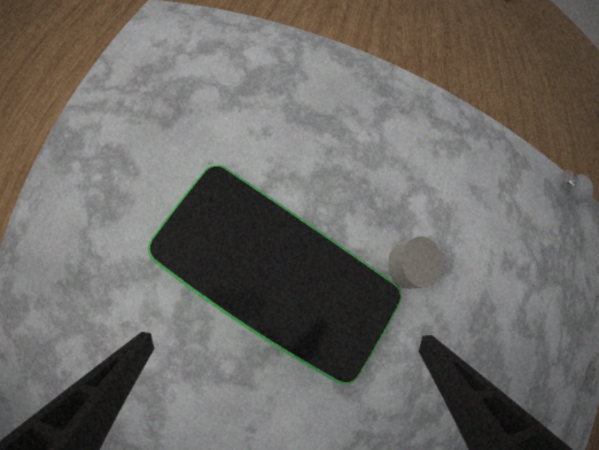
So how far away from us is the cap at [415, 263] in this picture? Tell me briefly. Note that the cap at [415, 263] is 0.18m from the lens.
The depth of the cap at [415, 263] is 0.18m.
